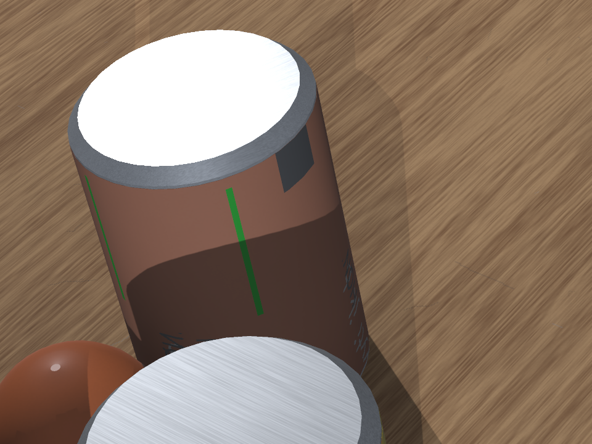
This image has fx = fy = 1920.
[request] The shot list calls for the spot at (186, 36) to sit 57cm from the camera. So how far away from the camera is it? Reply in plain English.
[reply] About 58cm.
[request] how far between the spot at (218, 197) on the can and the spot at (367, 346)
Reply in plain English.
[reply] Around 10cm.
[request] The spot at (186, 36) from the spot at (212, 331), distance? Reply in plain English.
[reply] Straight line: 9cm.
